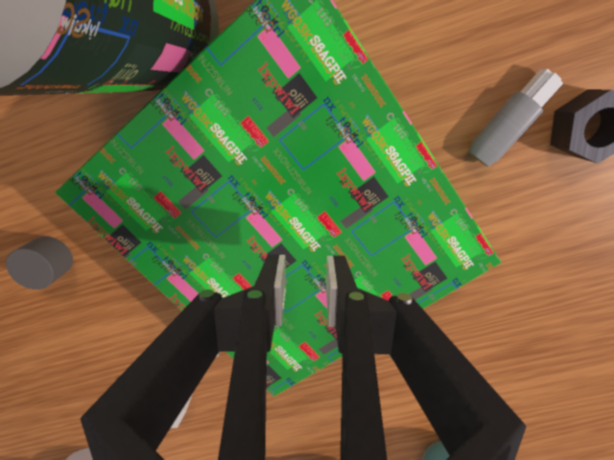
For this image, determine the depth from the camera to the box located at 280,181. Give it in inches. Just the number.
6.5
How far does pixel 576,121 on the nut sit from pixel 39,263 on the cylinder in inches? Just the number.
12.1
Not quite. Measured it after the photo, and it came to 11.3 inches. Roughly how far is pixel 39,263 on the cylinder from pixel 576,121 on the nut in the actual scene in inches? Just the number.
11.3
